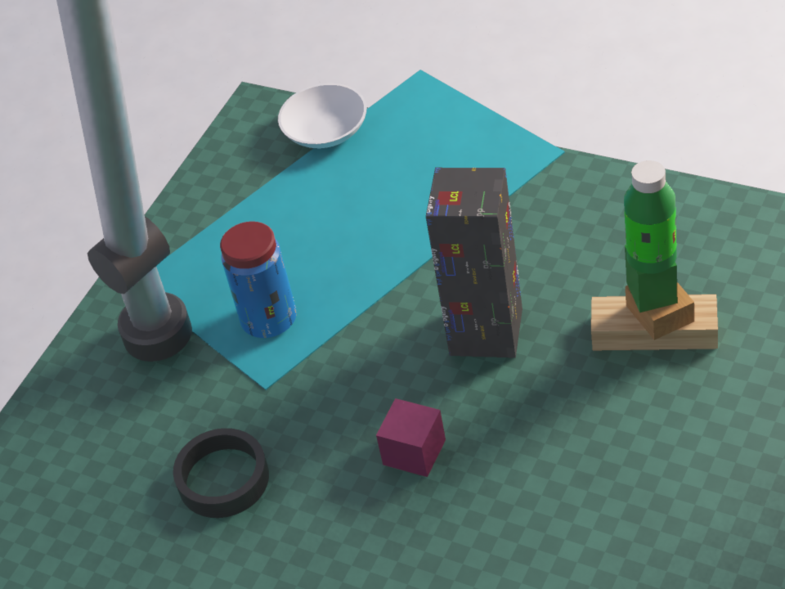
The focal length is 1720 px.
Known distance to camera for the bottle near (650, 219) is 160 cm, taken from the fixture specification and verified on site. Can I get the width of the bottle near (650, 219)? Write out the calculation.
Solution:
Distance = 160.0 cm, as given
Edges: (625, 218), (676, 216)
Size in pixels = sqrt((676 - 625)^2 + (218 - 216)^2) = 51 px
Real size = distance * size in pixels / focal length = 160.0 * 51 / 1720 = 4.7 cm
